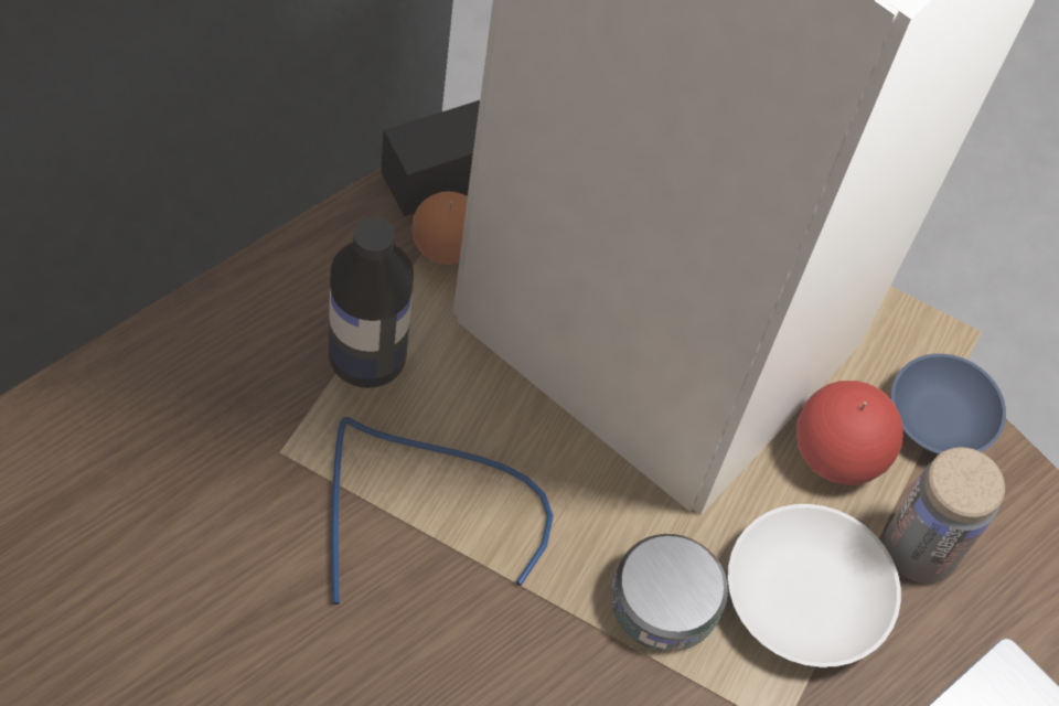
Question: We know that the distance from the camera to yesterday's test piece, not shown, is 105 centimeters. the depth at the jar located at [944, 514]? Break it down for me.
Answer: Real span ≈ 5.9 cm
Edges: (910, 492), (978, 537)
Apparent span = sqrt((978 - 910)^2 + (537 - 492)^2) = 82 px
Focal length ≈ 1870 px
Depth = focal length * real span / apparent span = 1870 * 5.9 / 82 = 134.5 cm
